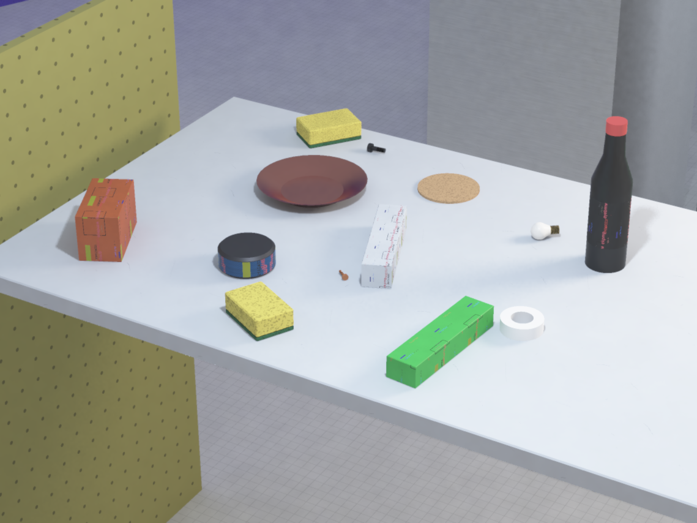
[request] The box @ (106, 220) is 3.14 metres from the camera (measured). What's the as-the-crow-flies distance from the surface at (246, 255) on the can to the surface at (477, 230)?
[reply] ~0.48 metres
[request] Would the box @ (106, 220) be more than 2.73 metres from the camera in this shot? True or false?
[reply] True
